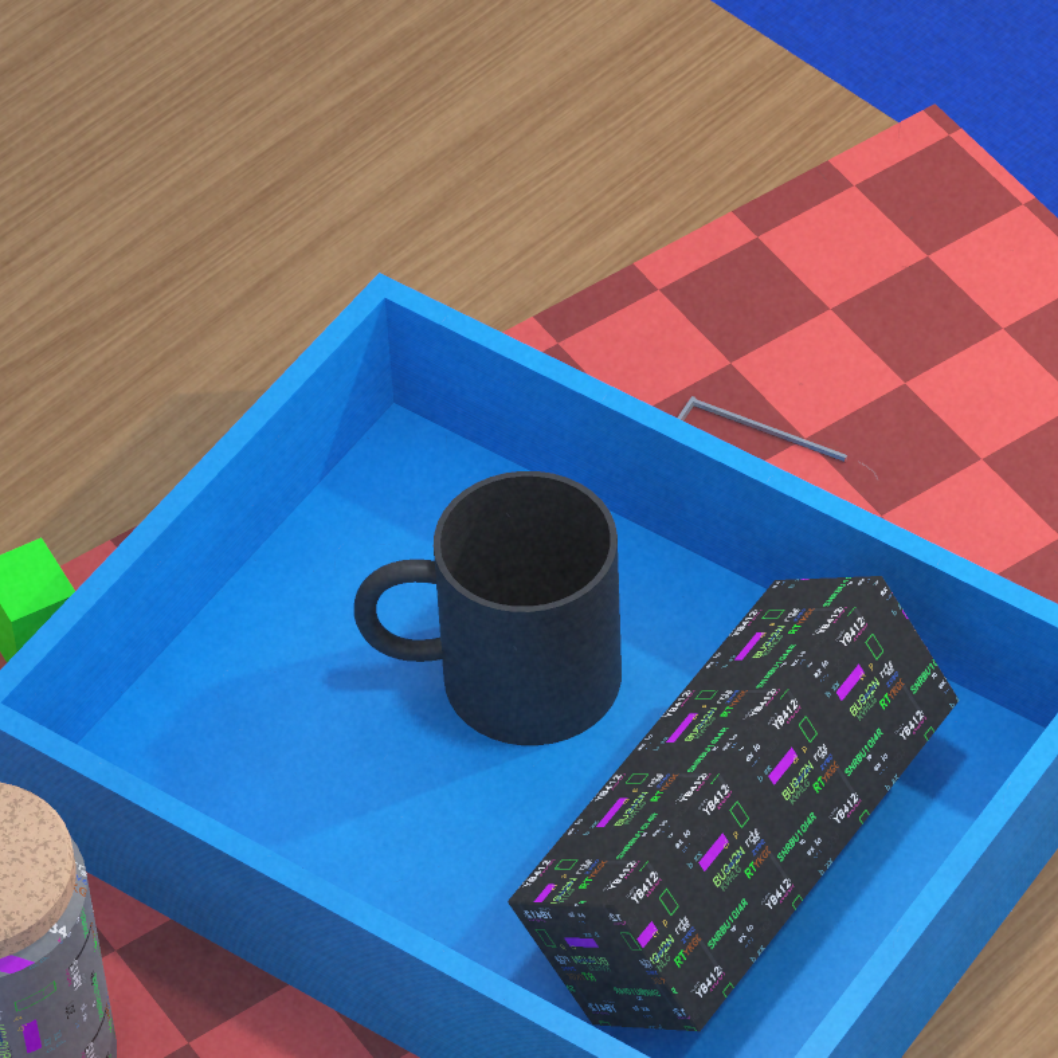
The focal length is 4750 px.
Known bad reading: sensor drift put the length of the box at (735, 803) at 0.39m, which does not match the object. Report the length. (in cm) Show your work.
Depth ≈ 199.9 cm
Edge pixels: (576, 999), (901, 608)
Size in pixels = sqrt((901 - 576)^2 + (999 - 608)^2) = 508 px
Actual size = depth * size in pixels / focal length = 199.9 * 508 / 4750 = 21.4 cm
